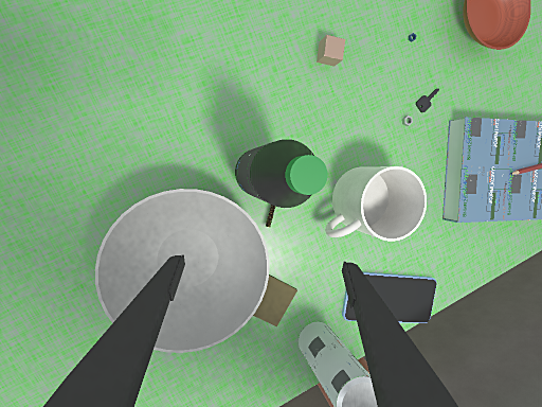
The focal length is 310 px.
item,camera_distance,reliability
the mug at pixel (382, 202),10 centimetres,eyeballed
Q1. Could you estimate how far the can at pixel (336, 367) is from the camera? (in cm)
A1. 36cm

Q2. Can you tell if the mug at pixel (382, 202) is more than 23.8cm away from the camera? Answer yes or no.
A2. Yes

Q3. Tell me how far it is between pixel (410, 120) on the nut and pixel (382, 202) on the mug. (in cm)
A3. 12.7cm

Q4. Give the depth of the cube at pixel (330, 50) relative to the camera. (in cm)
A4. 39.8cm

